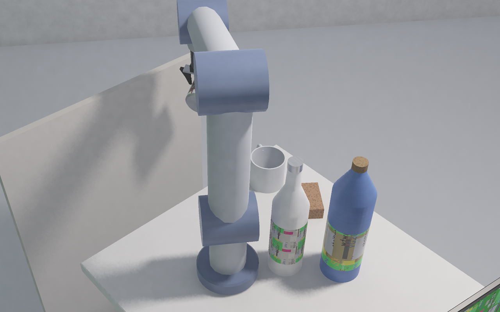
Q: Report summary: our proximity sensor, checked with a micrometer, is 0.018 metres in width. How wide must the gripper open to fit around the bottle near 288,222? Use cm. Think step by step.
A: Depth: about 121.1 cm
Opposite edges: (271, 214), (308, 217)
Span in the image = sqrt((308 - 271)^2 + (217 - 214)^2) = 37 px
Focal length: about 610 px
Real span = depth * span in the image / focal length = 121.1 * 37 / 610 = 7.3 cm
